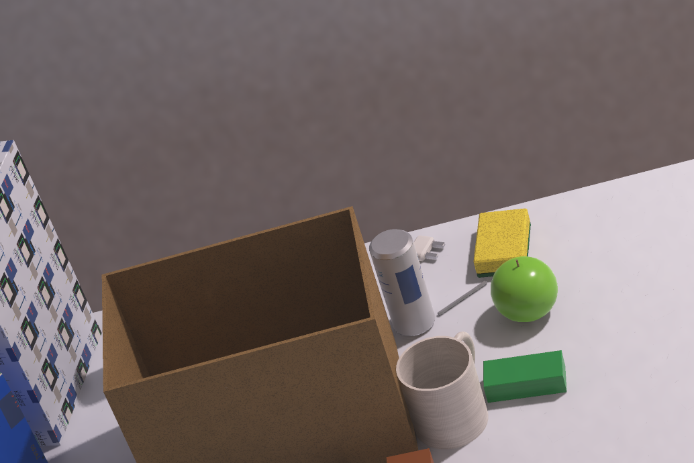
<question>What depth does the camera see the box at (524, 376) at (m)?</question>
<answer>2.03 m</answer>
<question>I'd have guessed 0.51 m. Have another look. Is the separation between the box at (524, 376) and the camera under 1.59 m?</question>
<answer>No</answer>
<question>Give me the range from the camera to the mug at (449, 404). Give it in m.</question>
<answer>1.97 m</answer>
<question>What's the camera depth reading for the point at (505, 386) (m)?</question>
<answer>2.03 m</answer>
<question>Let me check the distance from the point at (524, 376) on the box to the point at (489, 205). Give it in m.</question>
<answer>0.7 m</answer>
